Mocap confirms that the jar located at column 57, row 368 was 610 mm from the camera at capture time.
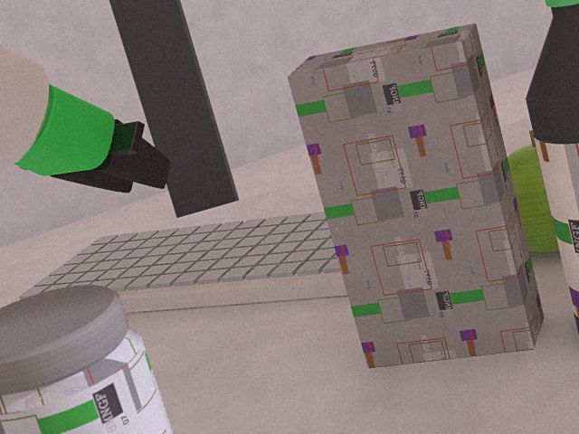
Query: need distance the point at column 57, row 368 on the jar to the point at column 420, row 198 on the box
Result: 331 mm
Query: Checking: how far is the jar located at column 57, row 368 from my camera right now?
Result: 610 mm
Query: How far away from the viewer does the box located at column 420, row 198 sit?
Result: 874 mm
